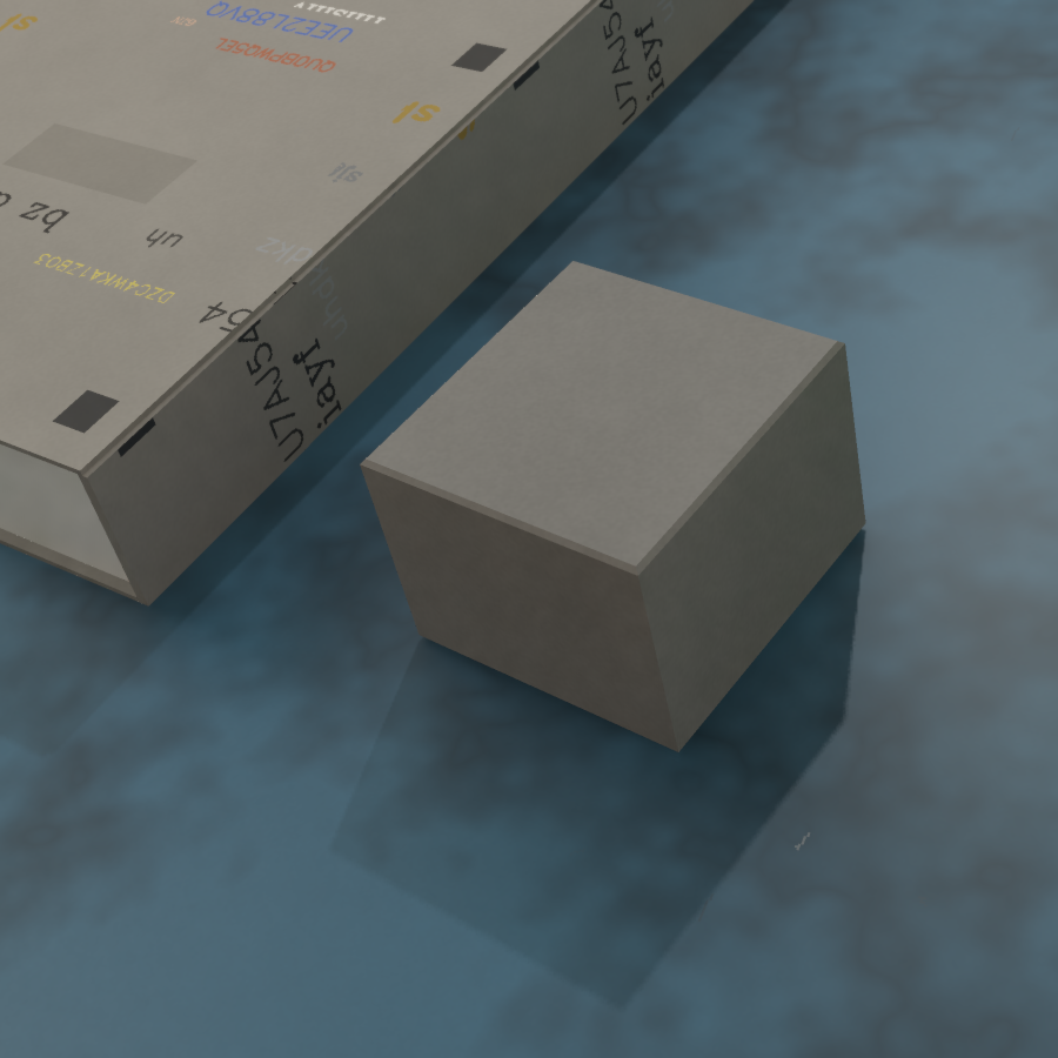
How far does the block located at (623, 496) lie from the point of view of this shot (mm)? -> 247 millimeters
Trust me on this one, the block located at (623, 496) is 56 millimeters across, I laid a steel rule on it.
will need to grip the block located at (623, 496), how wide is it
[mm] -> 56 millimeters
